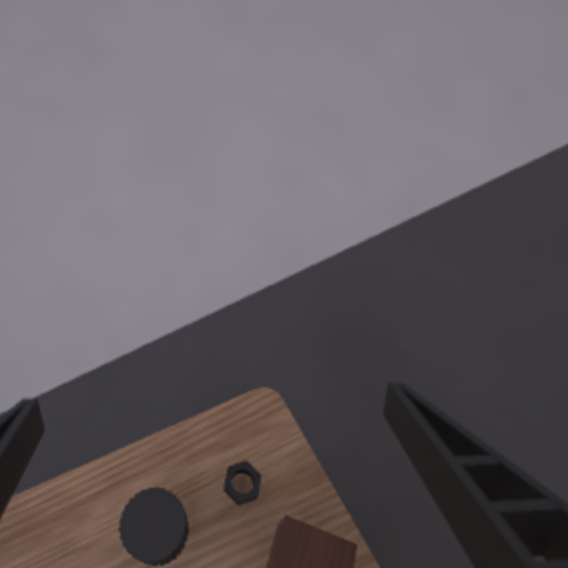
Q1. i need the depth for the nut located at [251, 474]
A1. Approx. 190 mm

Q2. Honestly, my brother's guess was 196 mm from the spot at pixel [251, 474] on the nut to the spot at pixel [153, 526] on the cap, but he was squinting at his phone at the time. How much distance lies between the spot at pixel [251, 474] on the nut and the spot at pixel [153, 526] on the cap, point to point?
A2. Approx. 50 mm

